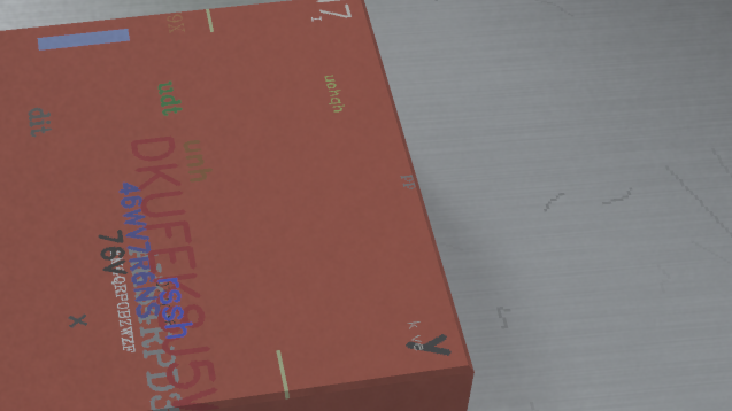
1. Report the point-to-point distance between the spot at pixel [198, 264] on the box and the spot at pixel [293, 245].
Approximately 15 millimetres.
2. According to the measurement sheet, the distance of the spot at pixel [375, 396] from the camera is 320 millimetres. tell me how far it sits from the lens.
You said it's 320 millimetres.
